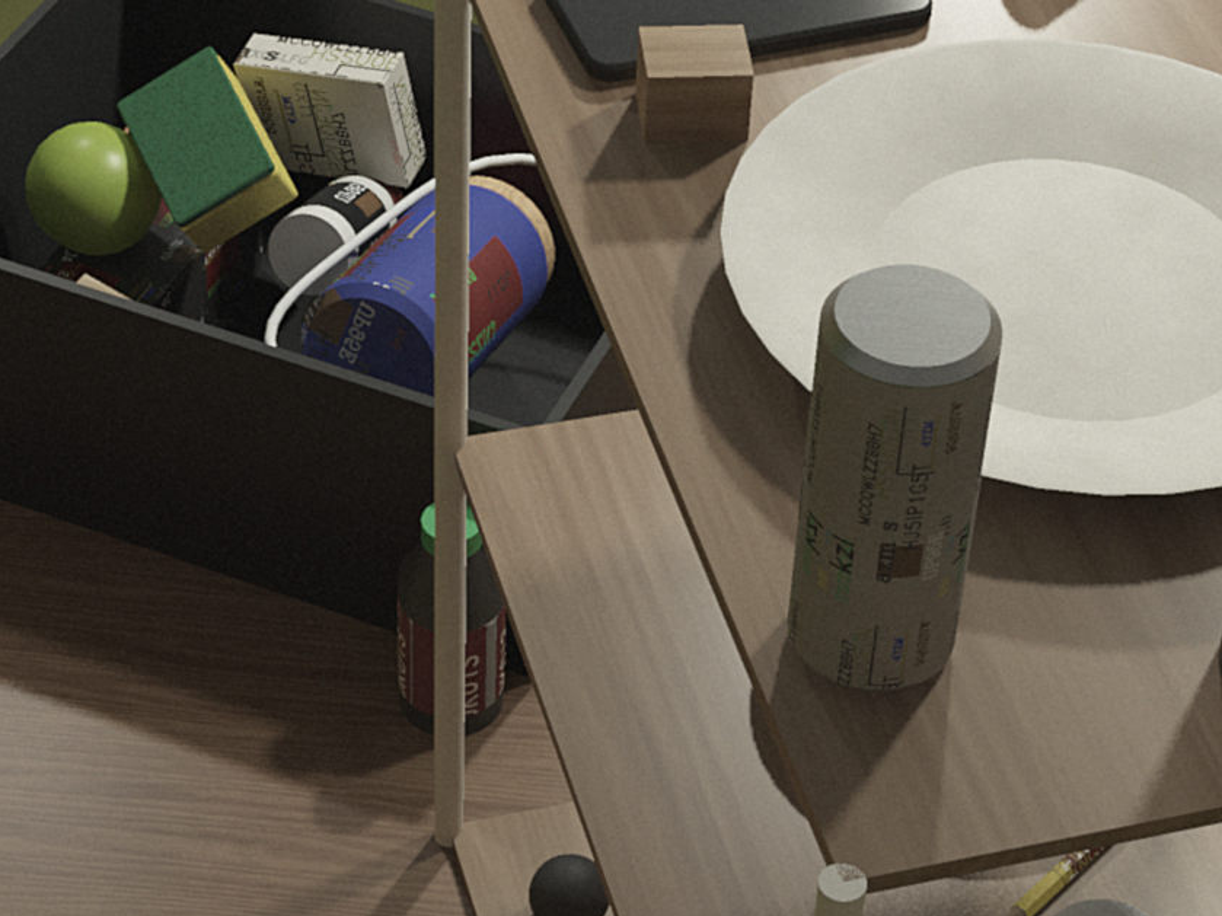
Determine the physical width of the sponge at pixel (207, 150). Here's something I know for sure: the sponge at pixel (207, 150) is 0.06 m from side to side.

0.06 m

